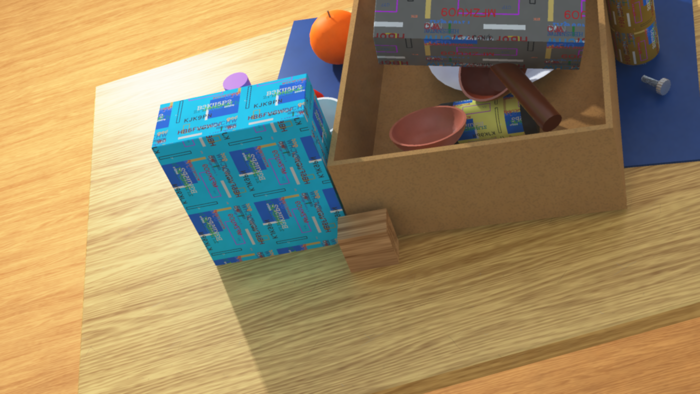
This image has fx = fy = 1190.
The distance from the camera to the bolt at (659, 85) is 1.36 metres.
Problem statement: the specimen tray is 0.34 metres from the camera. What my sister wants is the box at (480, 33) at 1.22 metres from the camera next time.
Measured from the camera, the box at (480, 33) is 1.26 metres away.
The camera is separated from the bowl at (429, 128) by 1.37 metres.
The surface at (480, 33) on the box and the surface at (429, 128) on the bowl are 0.15 metres apart.
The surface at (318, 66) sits 1.59 metres from the camera.
